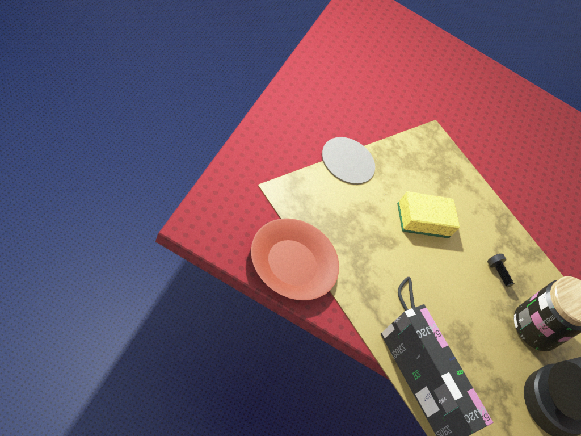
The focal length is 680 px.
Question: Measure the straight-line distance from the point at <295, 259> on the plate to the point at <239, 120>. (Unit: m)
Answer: 1.029

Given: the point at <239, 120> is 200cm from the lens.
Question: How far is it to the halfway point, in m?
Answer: 1

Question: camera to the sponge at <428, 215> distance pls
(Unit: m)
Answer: 1.141

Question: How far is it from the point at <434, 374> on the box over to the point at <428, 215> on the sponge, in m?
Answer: 0.301

